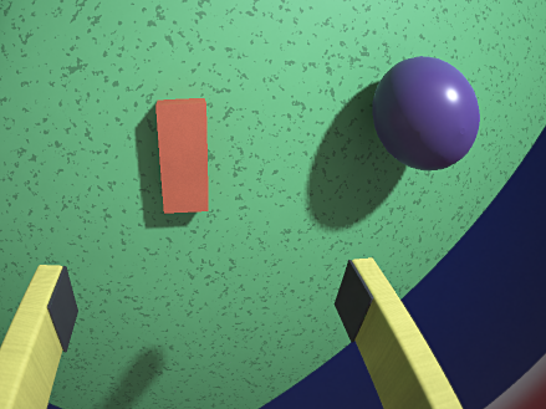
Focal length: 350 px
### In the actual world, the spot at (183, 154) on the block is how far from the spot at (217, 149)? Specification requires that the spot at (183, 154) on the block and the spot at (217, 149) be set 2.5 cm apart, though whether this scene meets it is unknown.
Approximately 2.6 cm.

